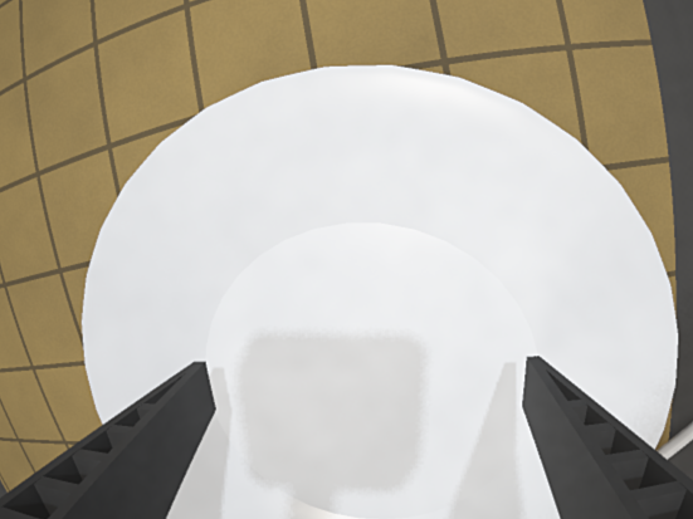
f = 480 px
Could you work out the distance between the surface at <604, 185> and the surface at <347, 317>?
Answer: 7 centimetres
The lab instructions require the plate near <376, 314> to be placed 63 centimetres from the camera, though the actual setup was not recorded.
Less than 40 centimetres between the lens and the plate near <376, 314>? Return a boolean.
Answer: true
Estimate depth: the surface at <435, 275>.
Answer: 12 centimetres
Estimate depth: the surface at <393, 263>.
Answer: 12 centimetres
